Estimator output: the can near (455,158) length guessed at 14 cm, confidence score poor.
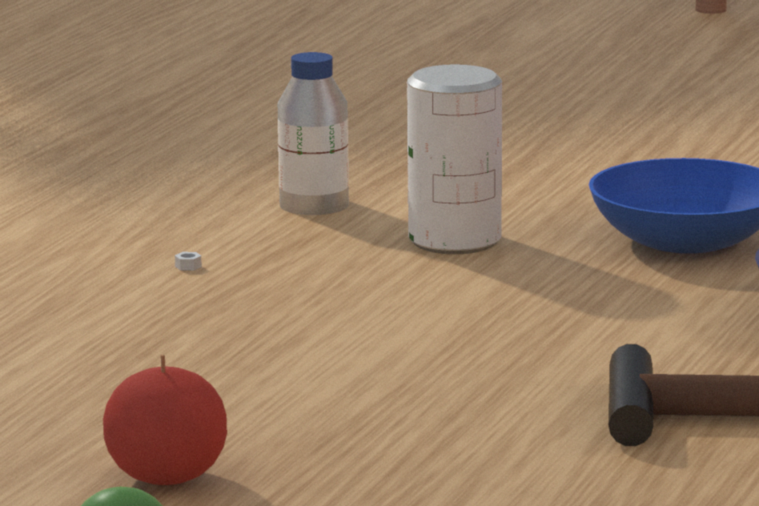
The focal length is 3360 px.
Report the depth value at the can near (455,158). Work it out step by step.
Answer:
Actual size ~ 13.3 cm
Edges: (454, 65), (454, 254)
Size in pixels = 254 - 65 = 189 px
Distance = focal length * actual size / size in pixels = 3360 * 13.3 / 189 = 236.4 cm
